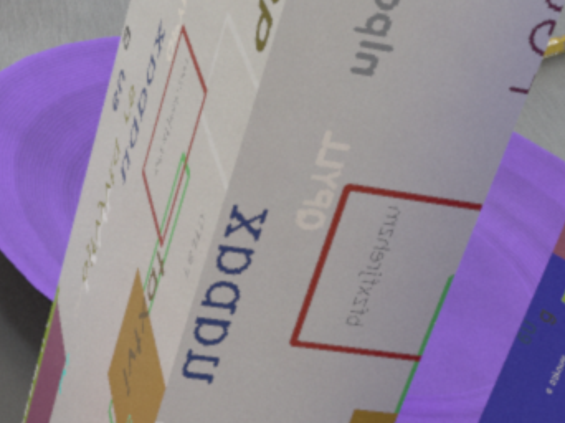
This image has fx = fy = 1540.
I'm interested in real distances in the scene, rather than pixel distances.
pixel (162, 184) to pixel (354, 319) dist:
44 mm
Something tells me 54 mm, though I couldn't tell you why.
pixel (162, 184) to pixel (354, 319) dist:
44 mm
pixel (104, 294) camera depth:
296 mm
